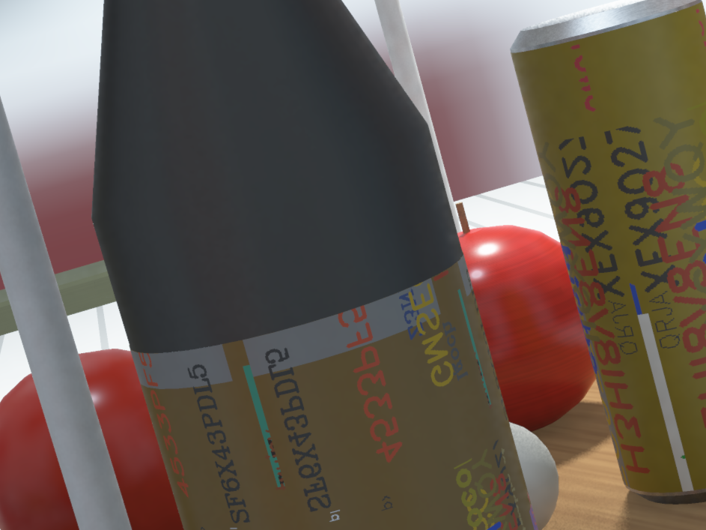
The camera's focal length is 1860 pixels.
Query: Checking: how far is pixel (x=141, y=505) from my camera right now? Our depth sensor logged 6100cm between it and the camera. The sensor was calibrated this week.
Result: 6100cm can't be right. It looks like about 56cm.
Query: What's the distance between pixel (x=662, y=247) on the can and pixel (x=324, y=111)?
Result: 20.8cm
